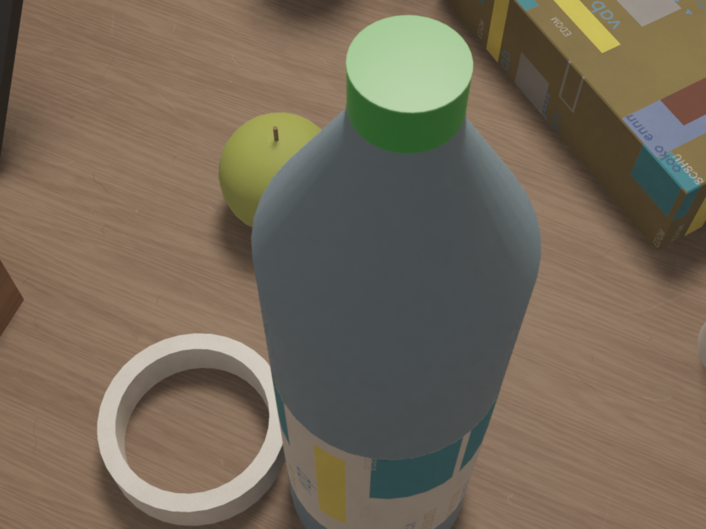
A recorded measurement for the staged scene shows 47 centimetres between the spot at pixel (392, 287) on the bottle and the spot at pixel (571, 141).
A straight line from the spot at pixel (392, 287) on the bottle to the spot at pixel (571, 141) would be 47 centimetres long.
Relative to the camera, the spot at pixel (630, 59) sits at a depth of 73.2 centimetres.
